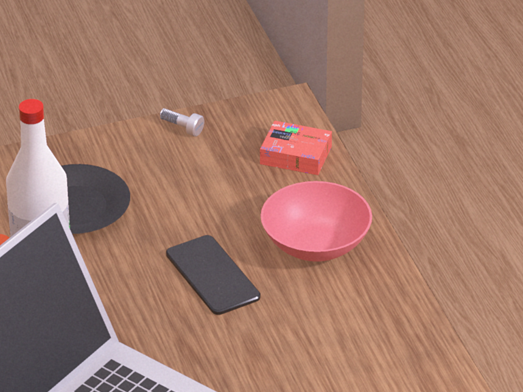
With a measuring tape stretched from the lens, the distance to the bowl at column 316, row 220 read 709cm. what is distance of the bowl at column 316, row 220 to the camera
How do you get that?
Depth ~ 709.0 cm (from the question)
There's nothing to calculate: the depth is 709.0 cm.
